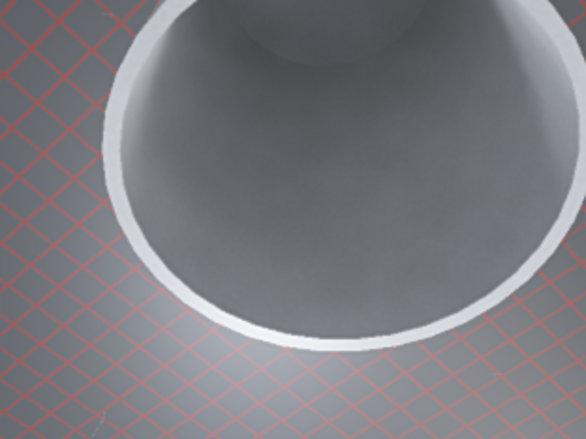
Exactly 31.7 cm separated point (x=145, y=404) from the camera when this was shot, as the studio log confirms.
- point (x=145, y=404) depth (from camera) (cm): 31.7
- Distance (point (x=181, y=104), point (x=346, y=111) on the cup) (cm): 4.9
